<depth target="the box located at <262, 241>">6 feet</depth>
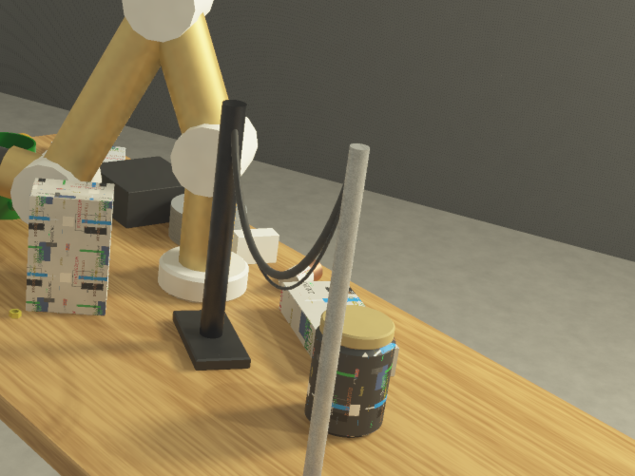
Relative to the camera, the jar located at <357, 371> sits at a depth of 5 feet.
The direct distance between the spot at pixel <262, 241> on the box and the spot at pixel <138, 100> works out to 1 foot.
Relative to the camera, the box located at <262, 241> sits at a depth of 6 feet.
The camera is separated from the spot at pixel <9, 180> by 6 feet.
